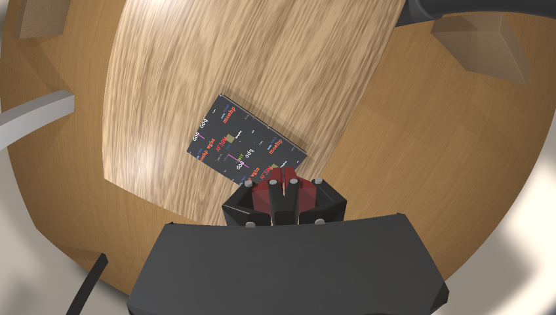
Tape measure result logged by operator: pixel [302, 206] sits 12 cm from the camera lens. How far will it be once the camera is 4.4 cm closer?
7.6 cm

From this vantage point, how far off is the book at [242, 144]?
roughly 36.9 cm

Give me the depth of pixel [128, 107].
roughly 34.6 cm

